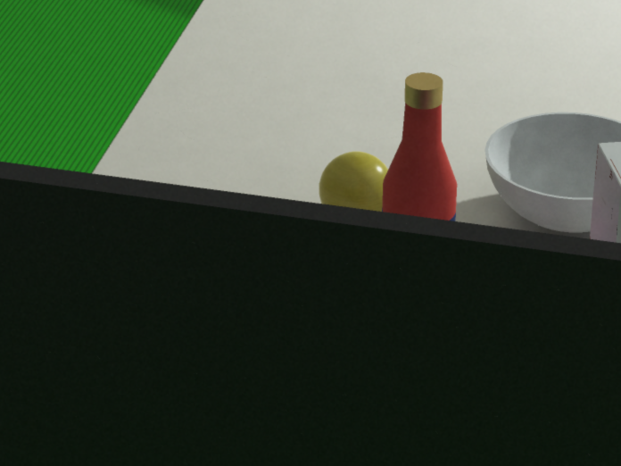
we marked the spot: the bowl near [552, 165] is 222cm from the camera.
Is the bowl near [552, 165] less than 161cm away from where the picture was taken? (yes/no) no
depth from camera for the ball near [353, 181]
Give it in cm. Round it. 211cm
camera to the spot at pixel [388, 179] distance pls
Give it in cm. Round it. 193cm
